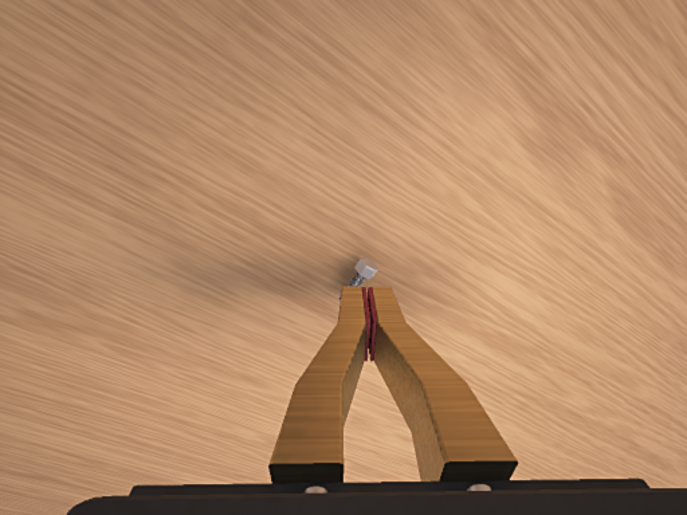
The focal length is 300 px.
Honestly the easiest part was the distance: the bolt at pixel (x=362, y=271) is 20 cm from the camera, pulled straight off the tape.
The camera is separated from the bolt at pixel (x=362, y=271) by 20 cm.
